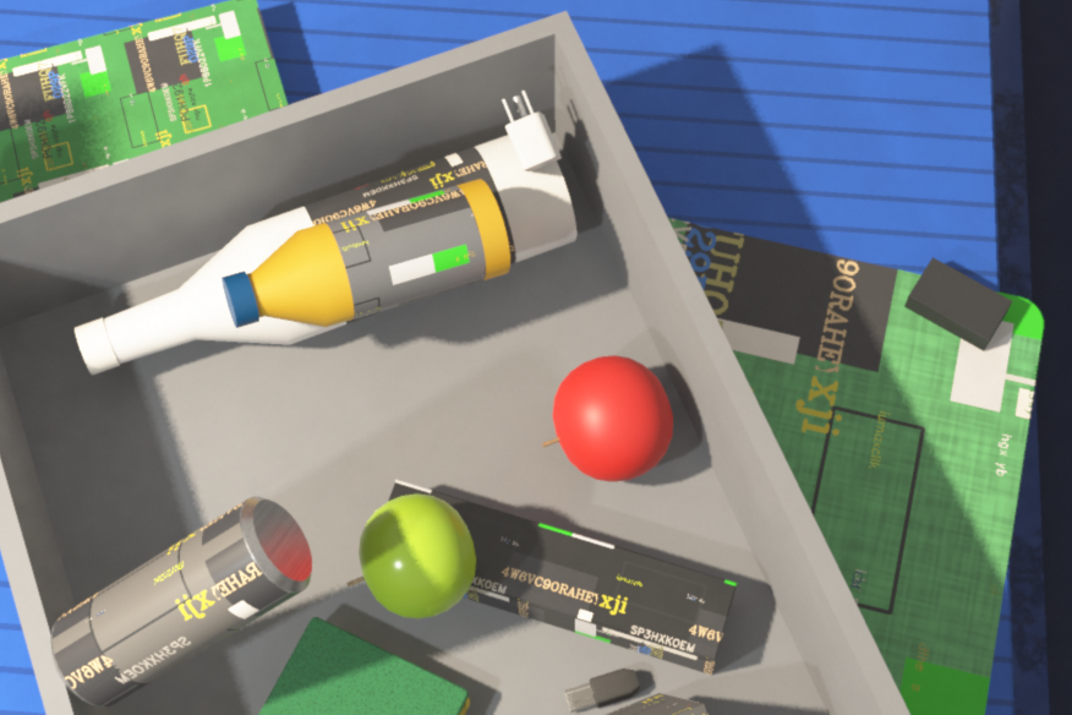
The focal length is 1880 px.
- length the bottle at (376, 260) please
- I make the bottle at (376, 260) about 16 cm.
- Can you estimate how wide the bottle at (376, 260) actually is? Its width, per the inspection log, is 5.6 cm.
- It's 5.6 cm, as stated.
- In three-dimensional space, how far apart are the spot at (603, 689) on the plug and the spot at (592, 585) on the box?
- It comes to 5.7 cm.
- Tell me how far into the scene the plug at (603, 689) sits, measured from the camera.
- That's 104.3 cm.
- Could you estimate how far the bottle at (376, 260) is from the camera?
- The depth is 104.2 cm.
